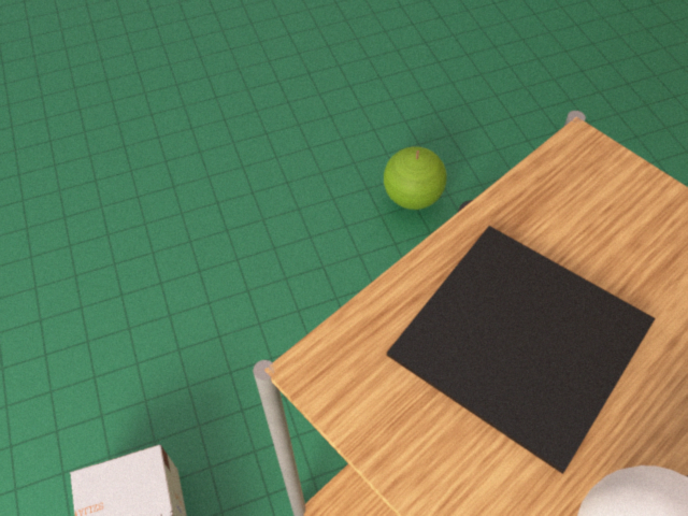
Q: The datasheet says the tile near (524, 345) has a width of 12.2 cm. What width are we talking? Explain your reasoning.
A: Real size ≈ 12.2 cm (given)
No estimate is needed, so the answer is 12.2 cm.
